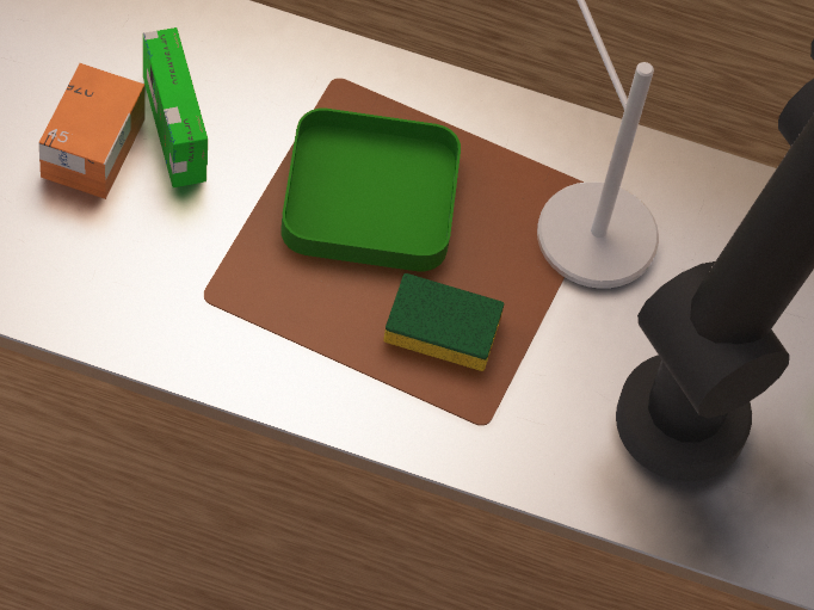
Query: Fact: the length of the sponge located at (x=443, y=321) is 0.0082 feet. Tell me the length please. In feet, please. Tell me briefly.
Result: I think there's been a mix-up: it looks like 0.4 feet, not 0.0082 feet.
